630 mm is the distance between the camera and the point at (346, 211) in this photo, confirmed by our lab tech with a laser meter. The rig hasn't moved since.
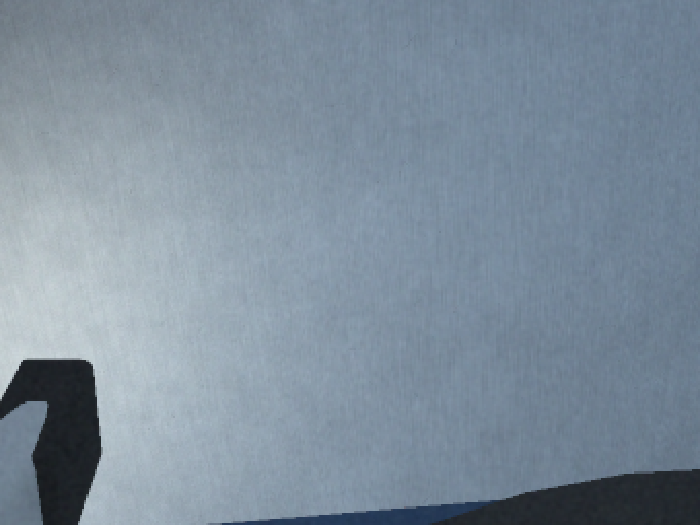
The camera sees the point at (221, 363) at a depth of 680 mm.
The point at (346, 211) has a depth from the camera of 630 mm.
